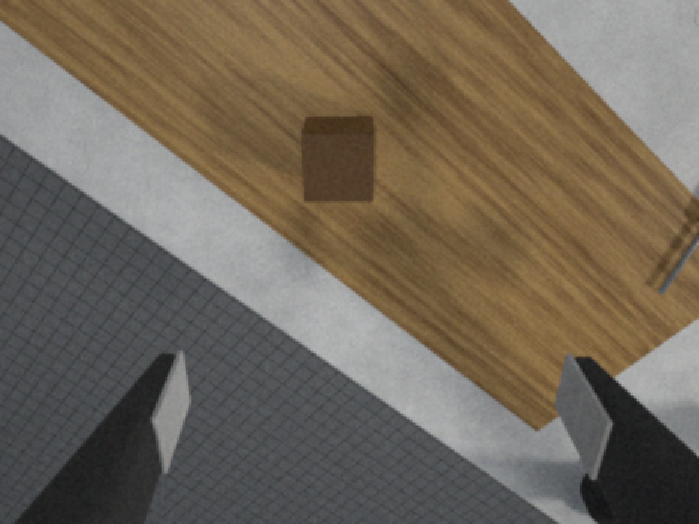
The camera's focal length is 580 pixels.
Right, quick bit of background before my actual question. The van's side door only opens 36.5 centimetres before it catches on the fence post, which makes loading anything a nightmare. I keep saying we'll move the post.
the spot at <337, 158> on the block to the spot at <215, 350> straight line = 113.1 centimetres.
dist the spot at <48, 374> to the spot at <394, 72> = 139.7 centimetres.
